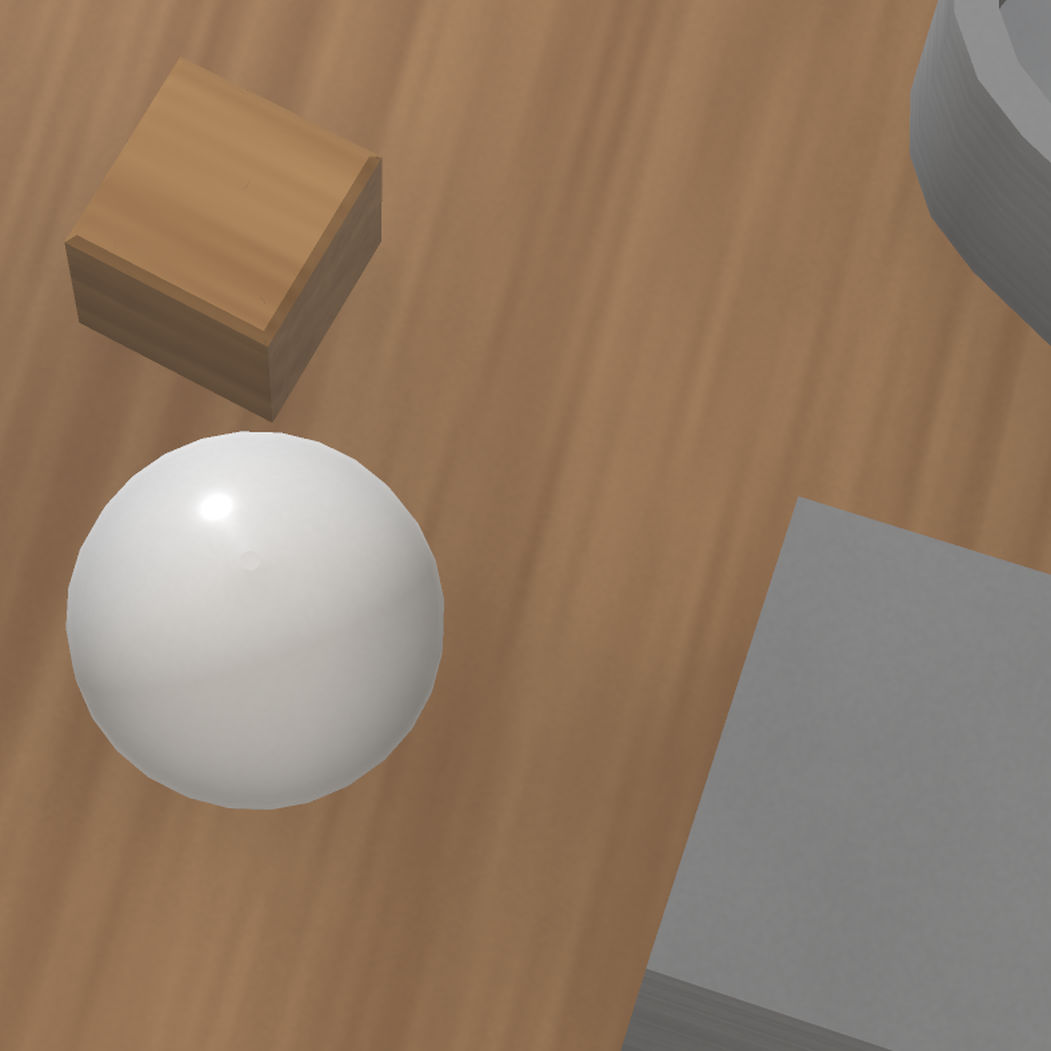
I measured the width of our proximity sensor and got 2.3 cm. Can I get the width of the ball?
3.9 cm
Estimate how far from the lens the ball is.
39.3 cm
